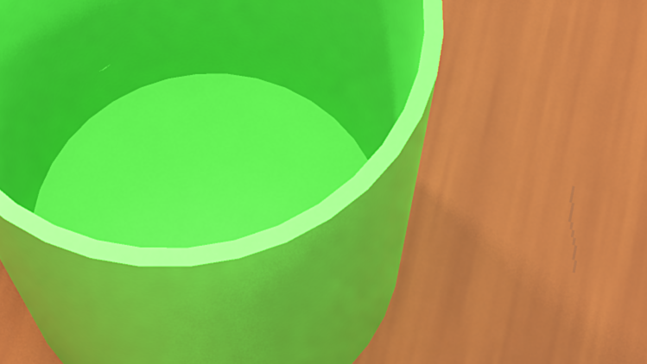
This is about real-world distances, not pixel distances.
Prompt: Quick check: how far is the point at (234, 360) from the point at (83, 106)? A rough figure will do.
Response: Approximately 9 cm.

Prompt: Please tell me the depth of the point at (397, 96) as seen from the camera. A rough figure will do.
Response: Approximately 28 cm.

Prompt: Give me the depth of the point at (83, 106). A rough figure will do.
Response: Approximately 33 cm.

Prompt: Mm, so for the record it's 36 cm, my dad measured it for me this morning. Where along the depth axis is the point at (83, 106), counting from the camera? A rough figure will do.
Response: 36 cm.

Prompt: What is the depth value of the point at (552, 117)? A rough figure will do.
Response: Approximately 38 cm.

